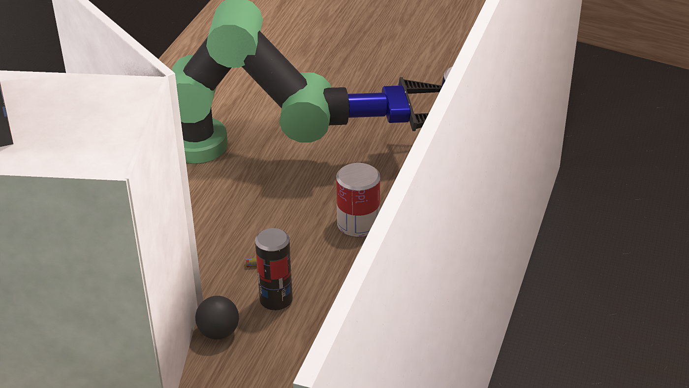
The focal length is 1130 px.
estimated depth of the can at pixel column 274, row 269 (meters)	1.74
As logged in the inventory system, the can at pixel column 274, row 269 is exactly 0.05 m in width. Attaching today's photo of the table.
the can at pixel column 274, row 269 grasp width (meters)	0.05
